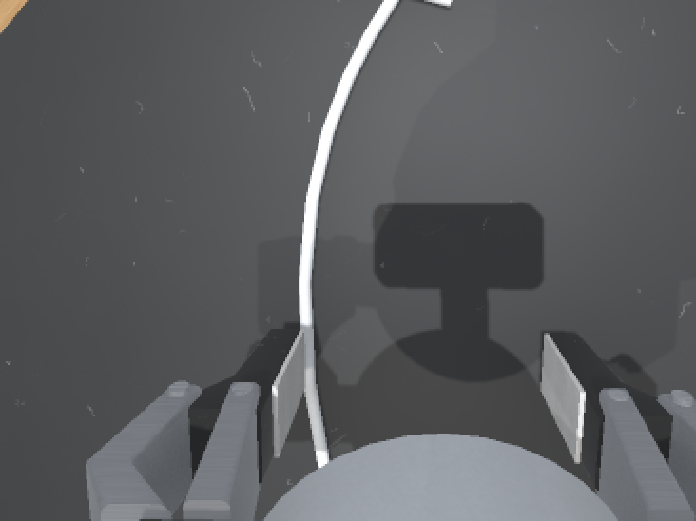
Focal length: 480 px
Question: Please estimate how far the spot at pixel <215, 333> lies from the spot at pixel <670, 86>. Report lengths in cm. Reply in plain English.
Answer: The Euclidean distance from the spot at pixel <215, 333> to the spot at pixel <670, 86> measures 17.1 cm.

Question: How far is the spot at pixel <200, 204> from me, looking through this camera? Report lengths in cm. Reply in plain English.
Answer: The camera is separated from the spot at pixel <200, 204> by 17.3 cm.

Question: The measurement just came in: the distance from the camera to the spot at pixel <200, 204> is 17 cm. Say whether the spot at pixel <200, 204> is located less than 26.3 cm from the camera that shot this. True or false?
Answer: True

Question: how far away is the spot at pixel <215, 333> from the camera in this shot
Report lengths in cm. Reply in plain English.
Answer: Measured from the camera, the spot at pixel <215, 333> is 17.8 cm away.

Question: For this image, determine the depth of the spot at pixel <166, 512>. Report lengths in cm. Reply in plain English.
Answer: The spot at pixel <166, 512> is at a depth of 9.2 cm.

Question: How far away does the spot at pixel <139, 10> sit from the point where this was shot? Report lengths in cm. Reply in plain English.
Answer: The range from the camera to the spot at pixel <139, 10> is 16.1 cm.

